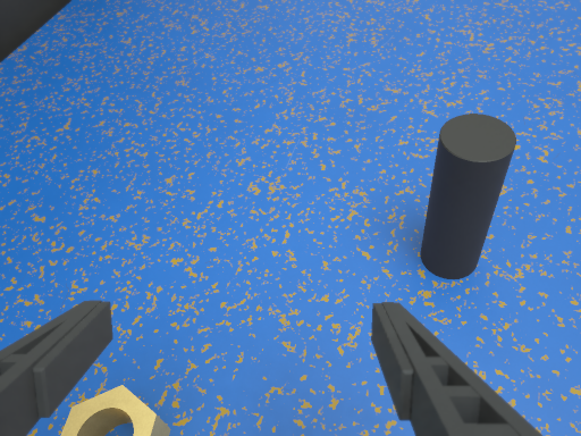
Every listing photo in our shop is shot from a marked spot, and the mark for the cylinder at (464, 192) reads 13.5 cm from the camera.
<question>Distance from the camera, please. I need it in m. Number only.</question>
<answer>0.135</answer>
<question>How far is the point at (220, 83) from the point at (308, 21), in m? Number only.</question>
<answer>0.075</answer>
